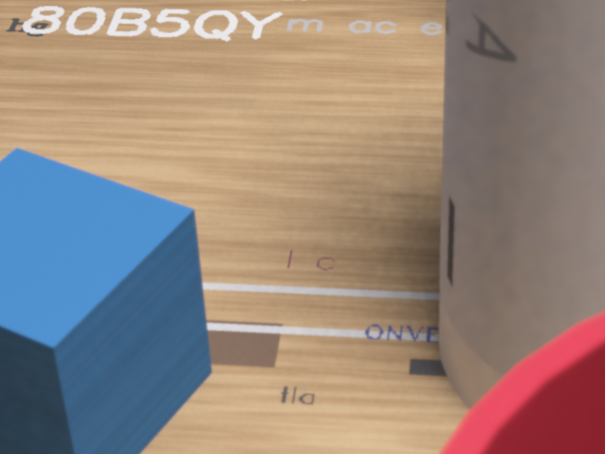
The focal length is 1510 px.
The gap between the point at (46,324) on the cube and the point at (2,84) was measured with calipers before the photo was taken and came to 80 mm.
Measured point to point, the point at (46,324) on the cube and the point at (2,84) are 80 mm apart.
